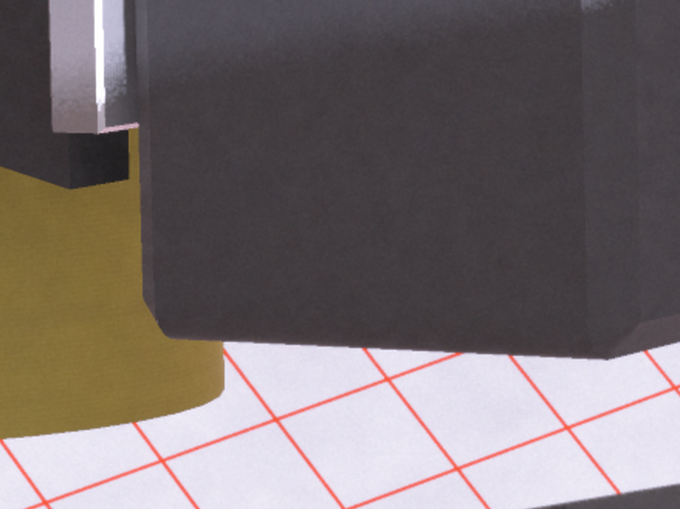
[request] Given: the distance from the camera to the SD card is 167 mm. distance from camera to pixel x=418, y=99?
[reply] 559 mm
